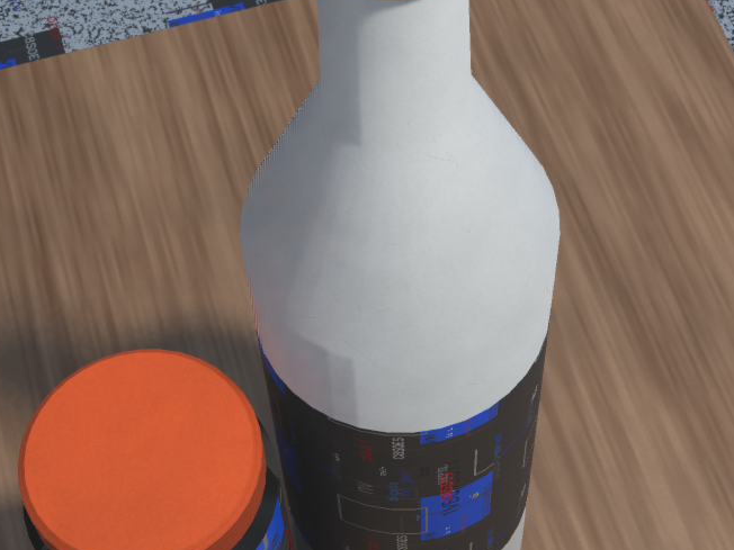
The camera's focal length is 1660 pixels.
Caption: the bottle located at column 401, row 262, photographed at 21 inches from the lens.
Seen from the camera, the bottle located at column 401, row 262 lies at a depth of 21 inches.
